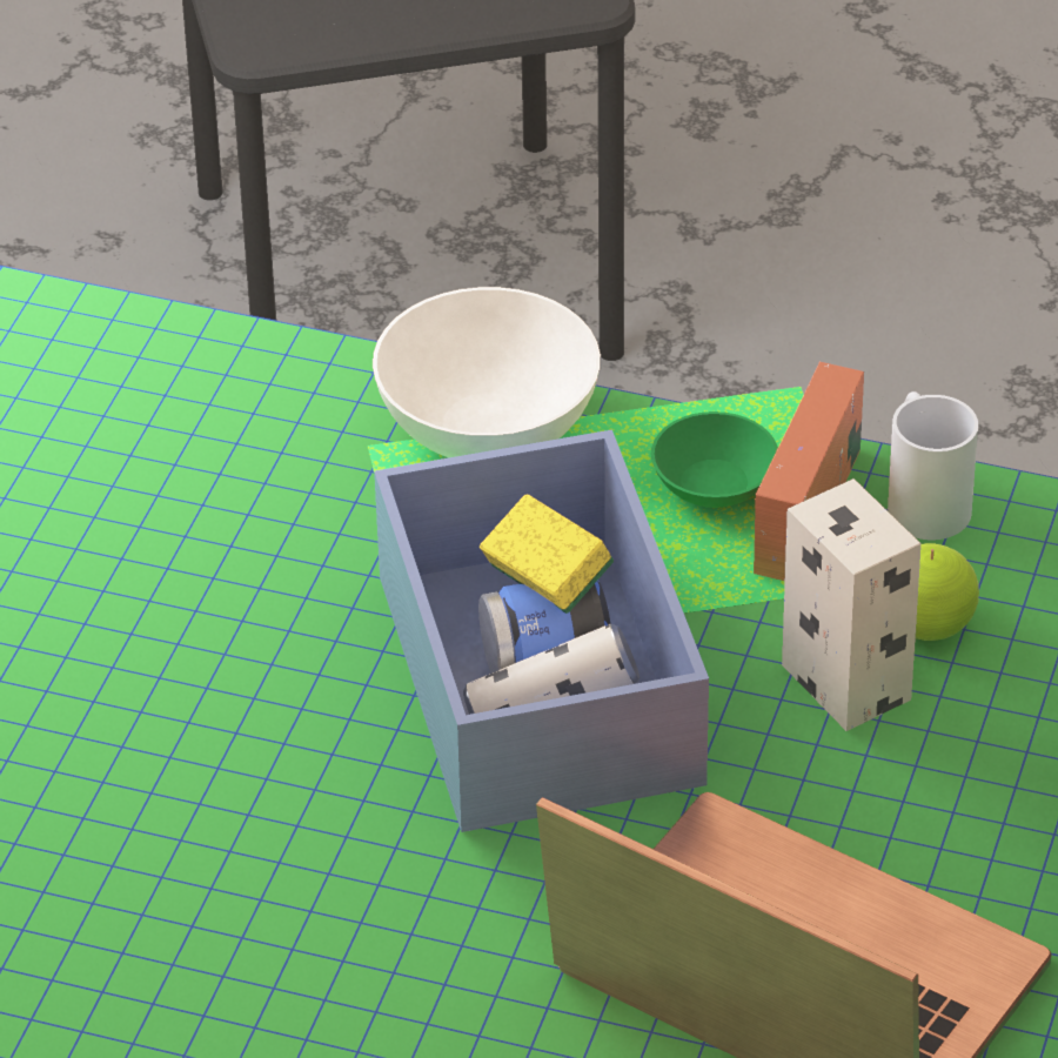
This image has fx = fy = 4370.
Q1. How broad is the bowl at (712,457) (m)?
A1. around 0.1 m

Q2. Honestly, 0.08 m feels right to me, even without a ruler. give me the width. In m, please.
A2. around 0.1 m

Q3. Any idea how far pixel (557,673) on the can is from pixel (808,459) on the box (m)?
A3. around 0.31 m

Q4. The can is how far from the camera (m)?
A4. around 3.45 m

